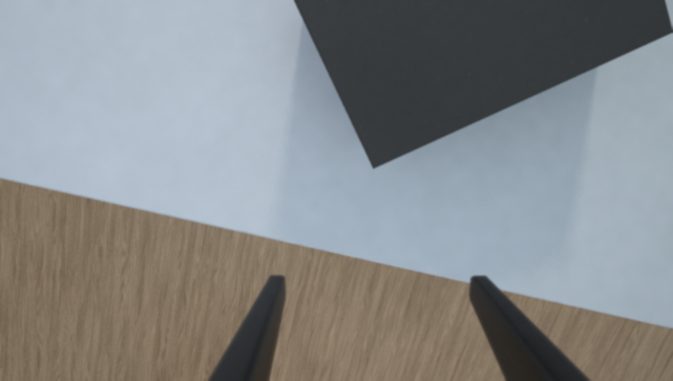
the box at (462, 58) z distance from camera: 19.9 centimeters.
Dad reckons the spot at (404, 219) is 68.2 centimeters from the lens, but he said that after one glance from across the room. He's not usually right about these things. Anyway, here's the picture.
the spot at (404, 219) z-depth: 28.4 centimeters.
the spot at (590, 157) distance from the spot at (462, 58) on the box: 12.6 centimeters.
